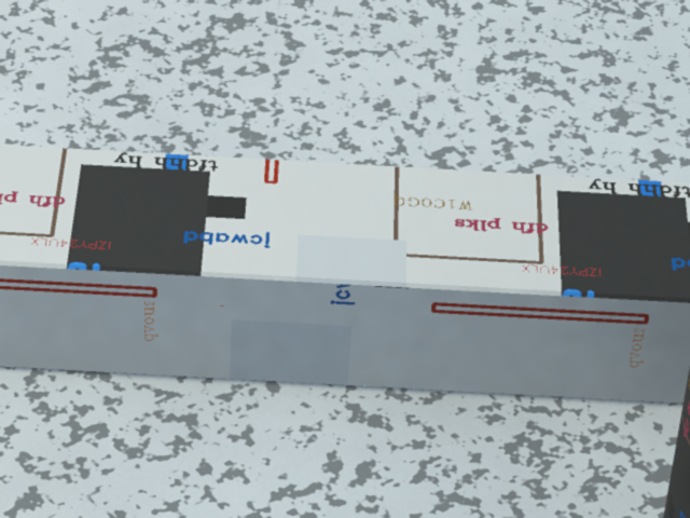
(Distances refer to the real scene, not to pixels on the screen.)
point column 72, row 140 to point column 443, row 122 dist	10.1 centimeters.
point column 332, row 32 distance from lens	84.1 centimeters.
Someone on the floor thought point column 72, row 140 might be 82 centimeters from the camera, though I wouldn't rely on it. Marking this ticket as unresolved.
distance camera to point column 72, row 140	79.9 centimeters.
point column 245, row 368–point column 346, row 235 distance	4.1 centimeters.
